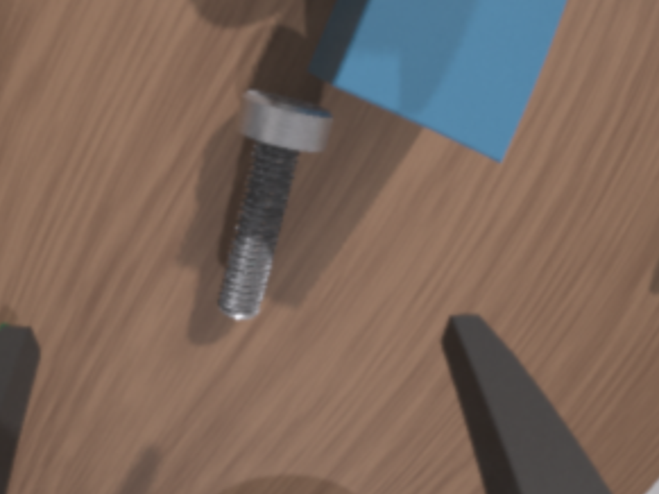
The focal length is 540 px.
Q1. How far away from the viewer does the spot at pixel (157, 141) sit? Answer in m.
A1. 0.182m

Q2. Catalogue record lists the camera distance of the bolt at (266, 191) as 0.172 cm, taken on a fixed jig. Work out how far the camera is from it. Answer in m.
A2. That 0.172 cm doesn't fit this picture. I'd estimate 0.172m.

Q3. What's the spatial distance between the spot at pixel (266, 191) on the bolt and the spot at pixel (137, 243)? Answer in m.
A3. 0.06m

